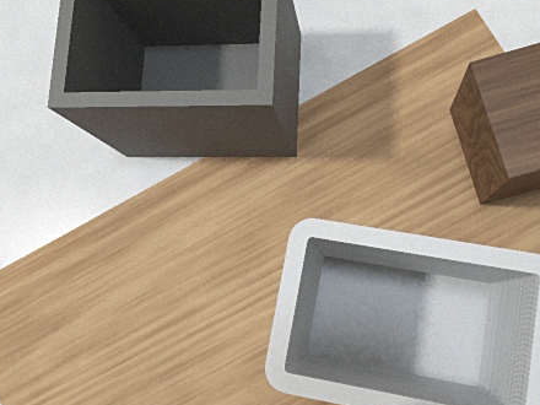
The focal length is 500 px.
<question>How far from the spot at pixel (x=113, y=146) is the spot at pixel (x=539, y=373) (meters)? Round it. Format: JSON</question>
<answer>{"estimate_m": 0.22}</answer>
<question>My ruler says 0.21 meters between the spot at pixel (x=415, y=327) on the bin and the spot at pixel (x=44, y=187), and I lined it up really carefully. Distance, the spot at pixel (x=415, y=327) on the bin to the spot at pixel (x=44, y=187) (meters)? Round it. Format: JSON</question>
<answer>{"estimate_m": 0.21}</answer>
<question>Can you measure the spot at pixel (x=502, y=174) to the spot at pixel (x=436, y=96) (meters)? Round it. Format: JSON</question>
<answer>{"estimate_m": 0.07}</answer>
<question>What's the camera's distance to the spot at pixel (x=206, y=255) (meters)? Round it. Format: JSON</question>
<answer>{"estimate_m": 0.26}</answer>
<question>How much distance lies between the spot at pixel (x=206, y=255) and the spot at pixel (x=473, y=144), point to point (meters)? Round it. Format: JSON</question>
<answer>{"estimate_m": 0.14}</answer>
